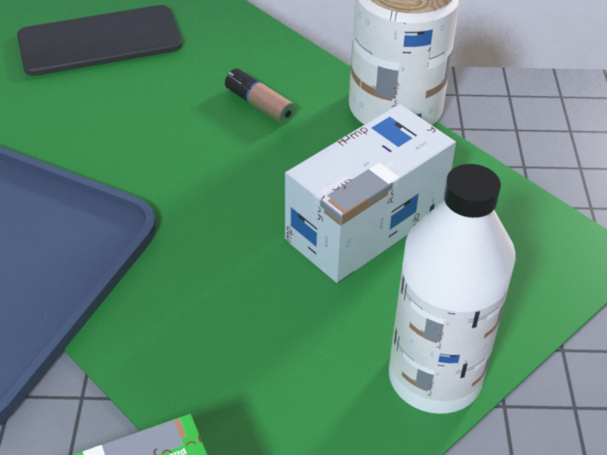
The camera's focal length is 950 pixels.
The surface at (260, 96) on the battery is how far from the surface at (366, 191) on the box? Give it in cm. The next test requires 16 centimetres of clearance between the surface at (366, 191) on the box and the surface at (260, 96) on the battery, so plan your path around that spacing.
approximately 20 centimetres

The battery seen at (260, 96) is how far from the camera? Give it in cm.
approximately 83.9 centimetres

